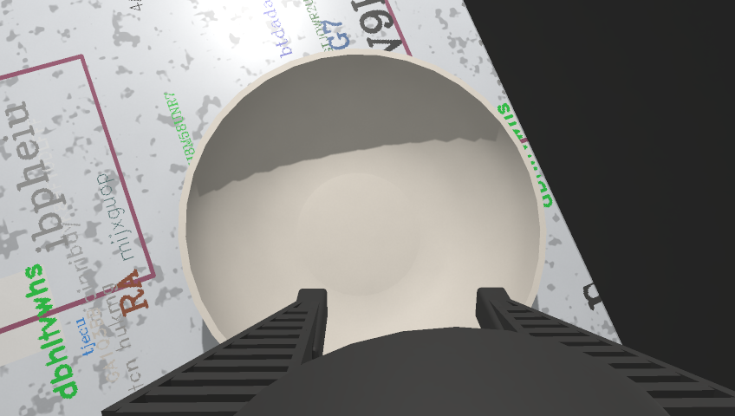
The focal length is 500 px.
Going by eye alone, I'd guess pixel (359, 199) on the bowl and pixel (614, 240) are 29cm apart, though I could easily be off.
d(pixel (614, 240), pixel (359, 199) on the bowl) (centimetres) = 103
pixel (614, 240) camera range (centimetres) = 112
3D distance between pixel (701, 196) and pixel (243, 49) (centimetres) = 124
